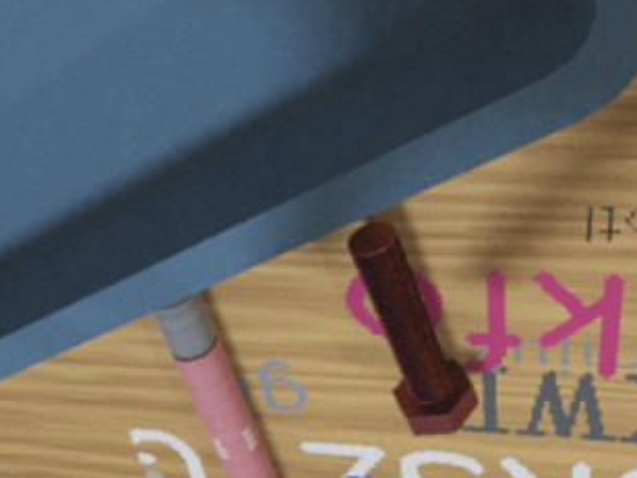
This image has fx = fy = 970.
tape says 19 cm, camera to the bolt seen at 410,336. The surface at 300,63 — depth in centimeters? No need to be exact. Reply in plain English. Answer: That's 16 cm.
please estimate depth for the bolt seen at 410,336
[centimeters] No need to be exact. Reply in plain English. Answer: You said it's 19 cm.
